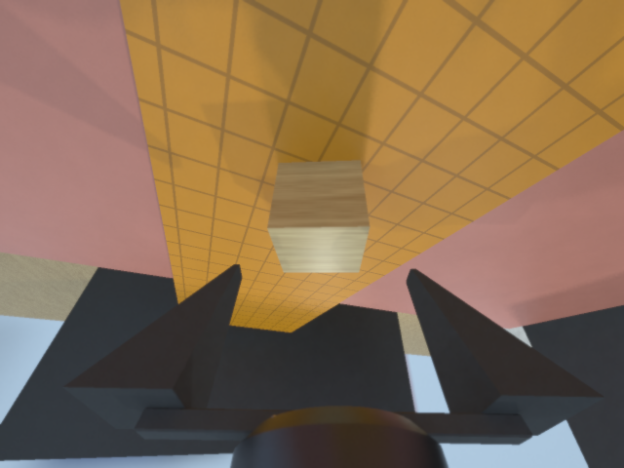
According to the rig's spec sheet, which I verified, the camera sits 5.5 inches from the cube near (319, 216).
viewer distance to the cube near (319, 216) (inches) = 5.5
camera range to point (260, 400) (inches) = 25.5
